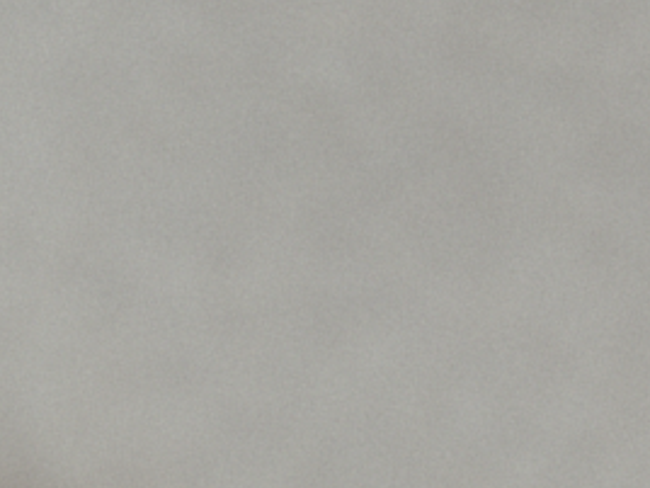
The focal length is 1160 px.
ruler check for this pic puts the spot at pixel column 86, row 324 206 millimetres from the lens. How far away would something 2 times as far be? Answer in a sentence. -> That would be 412 millimetres.
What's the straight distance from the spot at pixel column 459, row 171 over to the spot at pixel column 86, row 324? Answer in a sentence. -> Going straight from the spot at pixel column 459, row 171 to the spot at pixel column 86, row 324 covers 71 millimetres.
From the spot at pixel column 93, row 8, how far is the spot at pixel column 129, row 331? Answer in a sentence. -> Measured in 3D, the distance from the spot at pixel column 93, row 8 to the spot at pixel column 129, row 331 is 56 millimetres.
